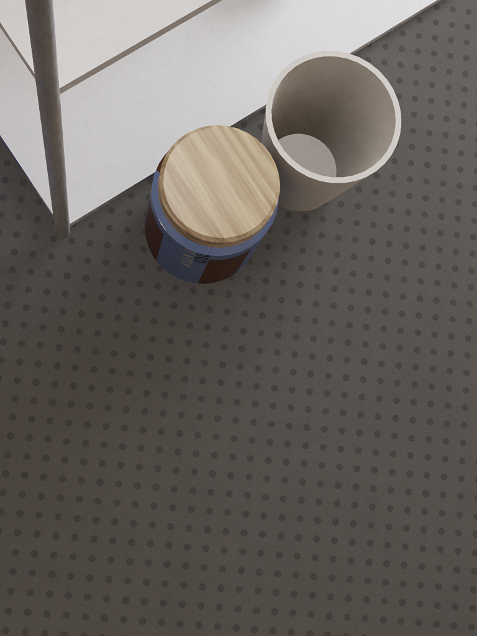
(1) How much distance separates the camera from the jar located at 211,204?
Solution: 21.1 inches or so.
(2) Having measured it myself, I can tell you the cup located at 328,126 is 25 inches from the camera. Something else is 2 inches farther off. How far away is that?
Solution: That would be 27 inches.
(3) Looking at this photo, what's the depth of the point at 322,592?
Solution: Depth: 24.2 inches.
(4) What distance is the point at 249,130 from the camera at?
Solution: It's 25.7 inches away.
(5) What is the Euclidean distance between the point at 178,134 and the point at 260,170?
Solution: It comes to 4.4 inches.
